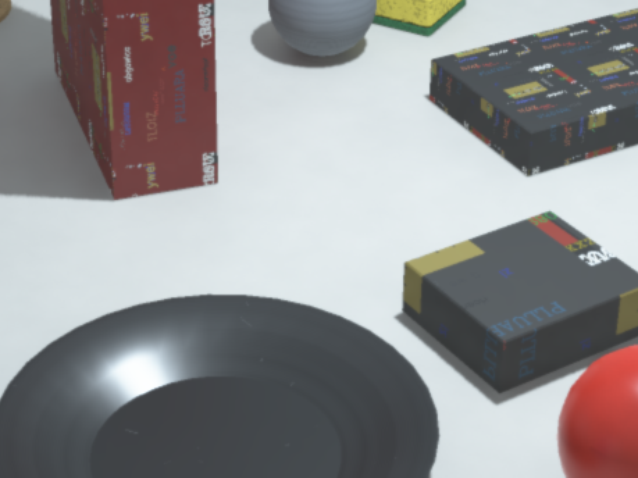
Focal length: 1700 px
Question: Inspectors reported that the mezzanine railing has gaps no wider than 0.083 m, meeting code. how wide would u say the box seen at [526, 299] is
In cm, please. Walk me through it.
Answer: Distance from the camera ≈ 79.4 cm
Opposite edges: (432, 336), (618, 259)
Span in the image = sqrt((618 - 432)^2 + (336 - 259)^2) = 201 px
Real span = distance from the camera * span in the image / focal length = 79.4 * 201 / 1700 = 9.4 cm
